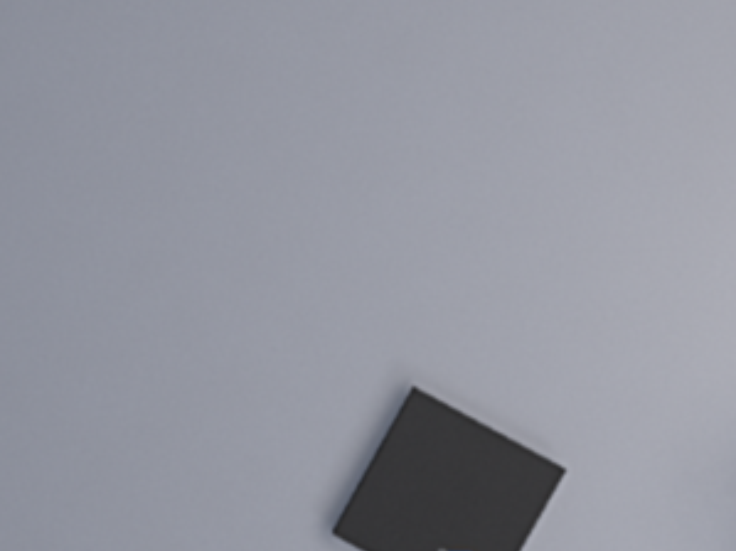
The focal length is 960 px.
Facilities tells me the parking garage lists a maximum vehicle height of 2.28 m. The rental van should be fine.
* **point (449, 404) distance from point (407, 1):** 0.191 m
